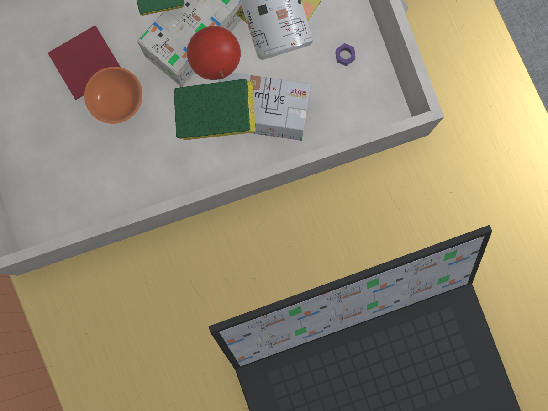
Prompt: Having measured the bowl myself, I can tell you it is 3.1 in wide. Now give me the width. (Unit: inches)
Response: 3.1 in

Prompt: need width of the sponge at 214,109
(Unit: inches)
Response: 2.7 in

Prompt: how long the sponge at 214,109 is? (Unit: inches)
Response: 4.2 in

